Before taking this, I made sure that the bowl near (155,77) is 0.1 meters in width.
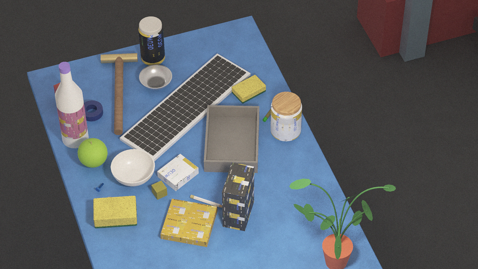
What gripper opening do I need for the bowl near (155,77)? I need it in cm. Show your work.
Actual span = 10.0 cm, as given
There's nothing to calculate: the width is 10.0 cm.
